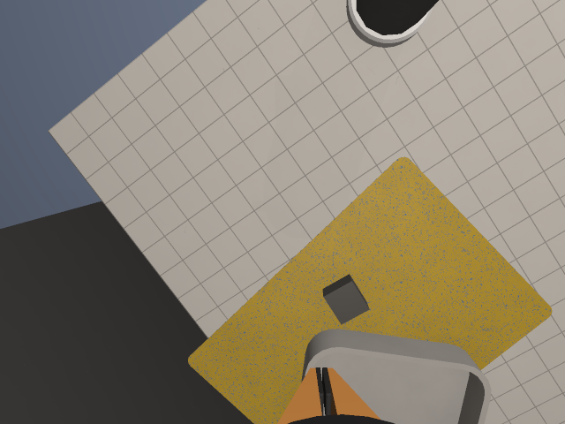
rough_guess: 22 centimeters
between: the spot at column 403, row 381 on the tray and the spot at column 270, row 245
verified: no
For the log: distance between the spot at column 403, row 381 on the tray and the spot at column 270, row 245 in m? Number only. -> 0.252
